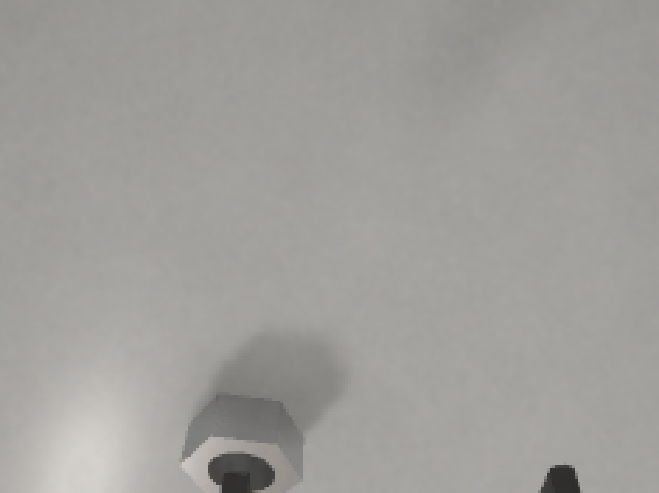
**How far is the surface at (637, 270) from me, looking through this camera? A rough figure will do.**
~14 cm

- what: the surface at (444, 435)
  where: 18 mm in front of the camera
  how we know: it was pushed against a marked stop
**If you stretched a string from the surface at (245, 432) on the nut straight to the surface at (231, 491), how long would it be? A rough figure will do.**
~5 cm

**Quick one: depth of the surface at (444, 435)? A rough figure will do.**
Roughly 18 cm. The 18 mm figure must have the wrong number or unit.

